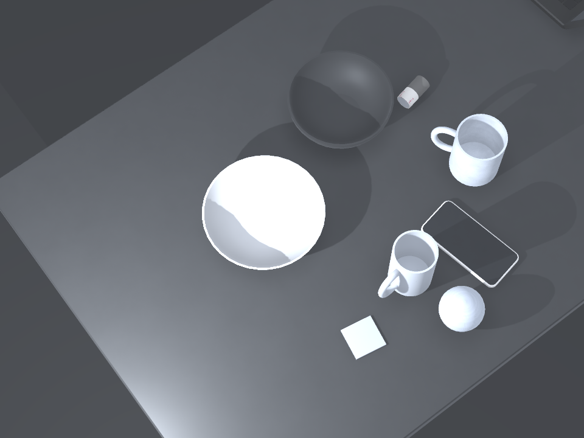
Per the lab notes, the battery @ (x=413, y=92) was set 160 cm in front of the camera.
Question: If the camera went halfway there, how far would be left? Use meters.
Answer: 0.8 meters

